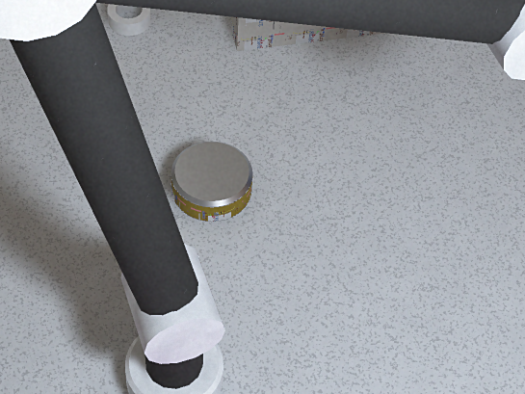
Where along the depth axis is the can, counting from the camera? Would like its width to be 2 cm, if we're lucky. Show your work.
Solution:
Actual size ≈ 8.2 cm
Opposite edges: (171, 181), (251, 181)
Size in pixels = 251 − 171 = 80 px
Focal length ≈ 1070 px
Depth = focal length × actual size / size in pixels = 1070 × 8.2 / 80 = 109.7 cm
